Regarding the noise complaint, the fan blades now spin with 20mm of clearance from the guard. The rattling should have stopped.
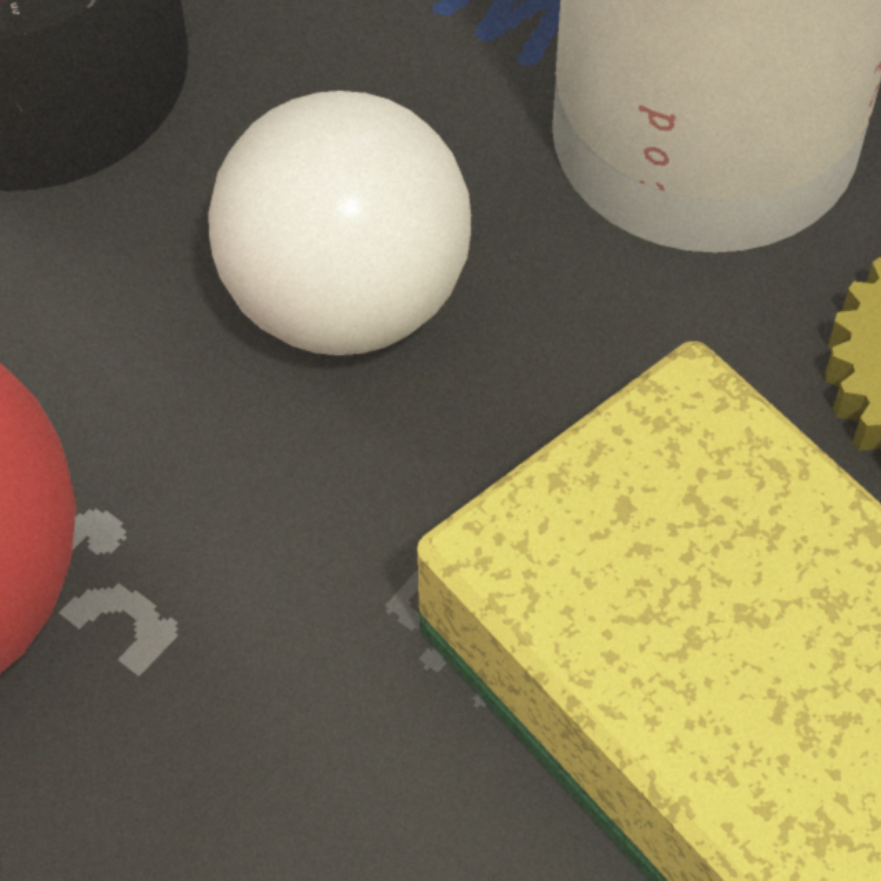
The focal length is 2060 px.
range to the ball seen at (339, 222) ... 316mm.
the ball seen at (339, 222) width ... 41mm.
